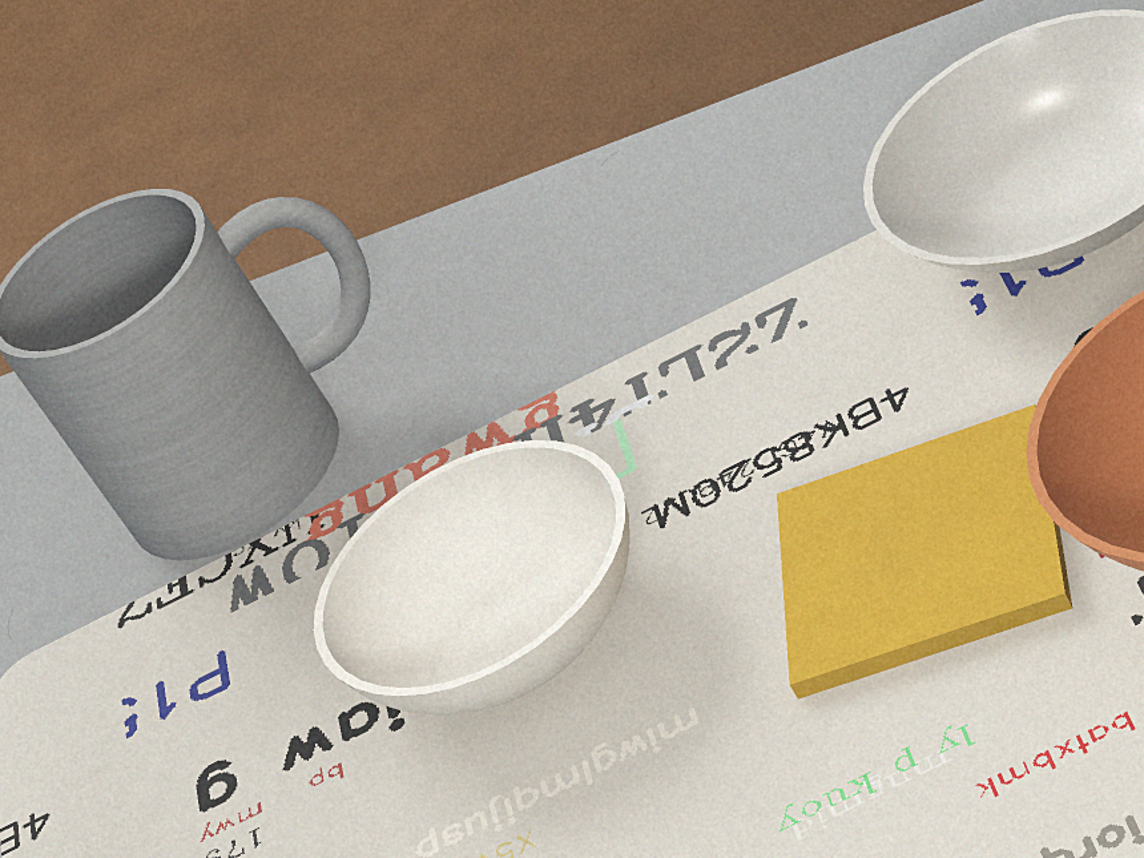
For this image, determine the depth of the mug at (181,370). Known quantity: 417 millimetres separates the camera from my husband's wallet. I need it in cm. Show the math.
True span: about 11.4 cm
Opposite edges: (68, 446), (355, 239)
Apparent span = sqrt((355 - 68)^2 + (446 - 239)^2) = 354 px
Focal length: about 3530 px
Depth = focal length * true span / apparent span = 3530 * 11.4 / 354 = 113.7 cm
